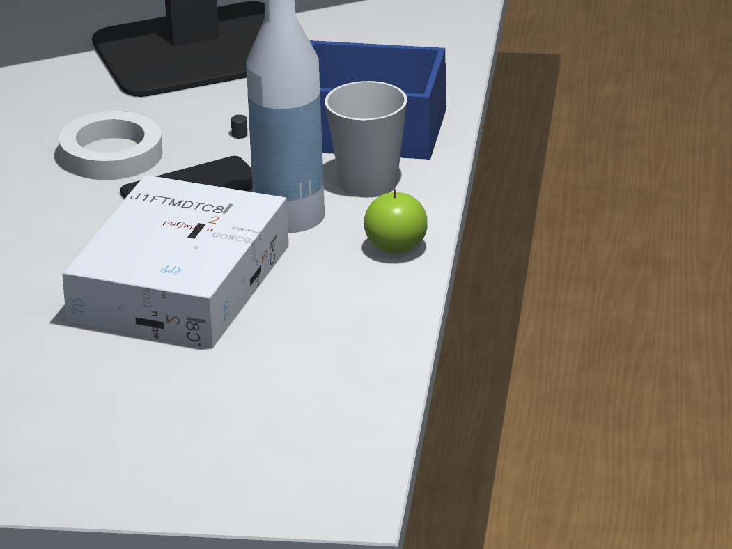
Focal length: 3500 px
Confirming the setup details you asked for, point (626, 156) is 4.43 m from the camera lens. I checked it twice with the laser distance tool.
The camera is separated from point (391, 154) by 2.94 m.
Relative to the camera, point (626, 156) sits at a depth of 4.43 m.
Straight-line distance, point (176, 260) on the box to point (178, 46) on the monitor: 0.45 m.
